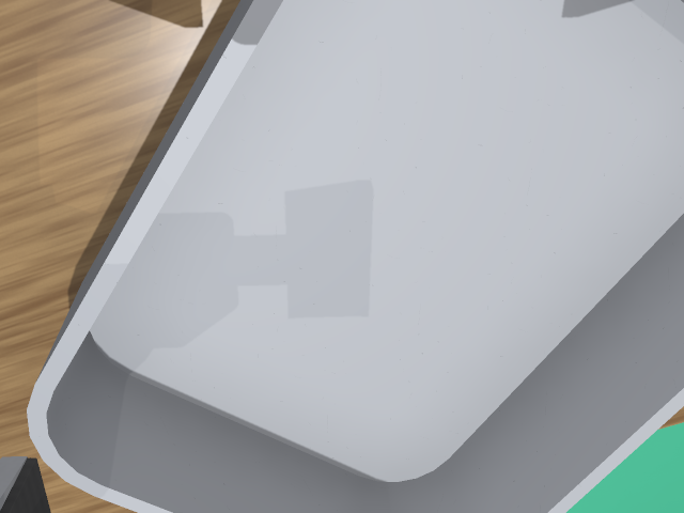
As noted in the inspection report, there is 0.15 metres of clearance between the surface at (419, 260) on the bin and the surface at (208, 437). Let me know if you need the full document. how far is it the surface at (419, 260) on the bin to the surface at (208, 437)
0.15 metres
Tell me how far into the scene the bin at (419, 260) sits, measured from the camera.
0.36 metres
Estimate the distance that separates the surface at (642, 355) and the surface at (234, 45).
0.243 metres
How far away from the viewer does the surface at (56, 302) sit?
0.357 metres
